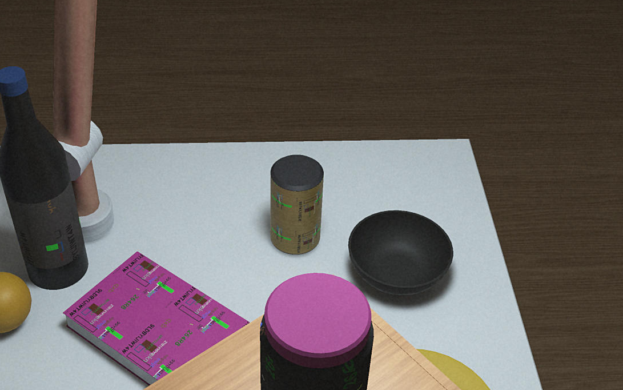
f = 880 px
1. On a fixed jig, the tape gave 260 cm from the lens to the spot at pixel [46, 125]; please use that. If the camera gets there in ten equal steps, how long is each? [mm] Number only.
260
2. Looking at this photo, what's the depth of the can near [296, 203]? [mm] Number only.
1056
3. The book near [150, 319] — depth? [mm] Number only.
1009
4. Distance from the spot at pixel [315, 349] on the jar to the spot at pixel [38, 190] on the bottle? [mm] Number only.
526
